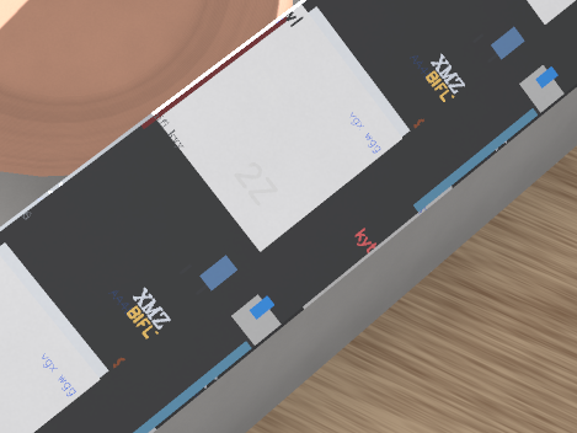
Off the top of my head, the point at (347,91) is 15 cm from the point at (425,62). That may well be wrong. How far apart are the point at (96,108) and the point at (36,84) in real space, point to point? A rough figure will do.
About 3 cm, straight-line.
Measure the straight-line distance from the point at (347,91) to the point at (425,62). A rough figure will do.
~2 cm
